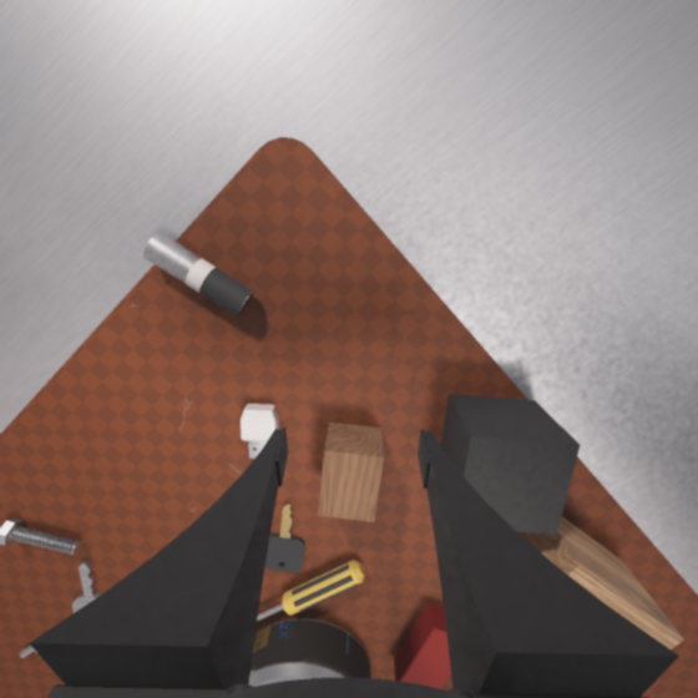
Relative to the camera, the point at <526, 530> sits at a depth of 17.6 cm.
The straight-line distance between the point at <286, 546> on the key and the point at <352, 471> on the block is 8.4 cm.
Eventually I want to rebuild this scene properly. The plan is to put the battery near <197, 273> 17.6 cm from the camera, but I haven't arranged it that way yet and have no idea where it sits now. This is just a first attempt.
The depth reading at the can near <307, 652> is 22.9 cm.
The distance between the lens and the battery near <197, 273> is 18 cm.
